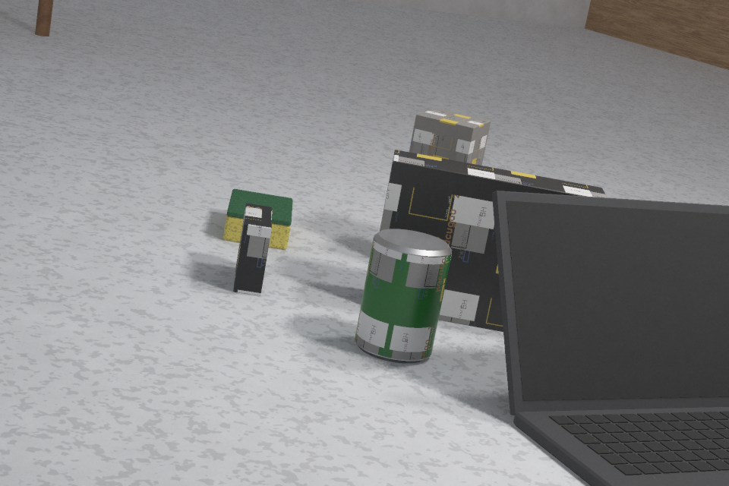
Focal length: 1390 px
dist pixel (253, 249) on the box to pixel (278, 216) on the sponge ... 0.2 meters
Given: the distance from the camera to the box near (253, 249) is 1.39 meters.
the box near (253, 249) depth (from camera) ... 1.39 meters
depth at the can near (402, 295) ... 1.26 meters
